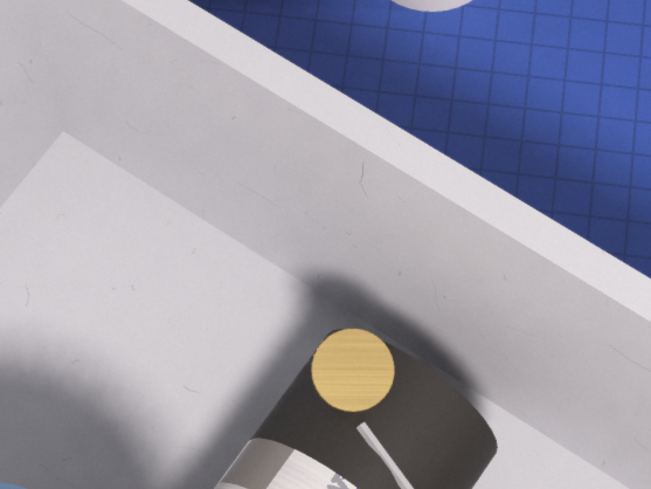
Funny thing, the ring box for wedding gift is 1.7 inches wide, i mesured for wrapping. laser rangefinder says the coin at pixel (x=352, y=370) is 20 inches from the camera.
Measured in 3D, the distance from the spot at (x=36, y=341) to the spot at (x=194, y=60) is 4.4 inches.
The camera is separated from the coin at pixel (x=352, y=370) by 20 inches.
